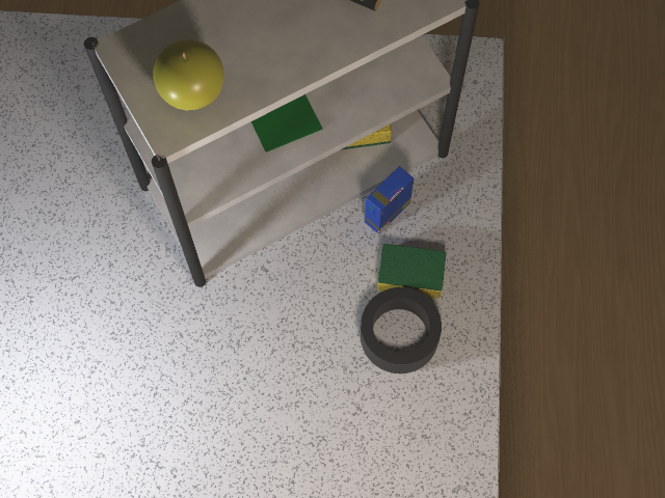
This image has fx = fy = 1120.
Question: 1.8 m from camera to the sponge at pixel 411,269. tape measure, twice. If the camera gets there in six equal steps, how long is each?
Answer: That comes to 0.3 m.

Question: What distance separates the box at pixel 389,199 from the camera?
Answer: 1.78 m from the camera.

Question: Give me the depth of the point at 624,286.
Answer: That's 2.83 m.

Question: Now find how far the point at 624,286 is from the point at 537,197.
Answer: 0.32 m

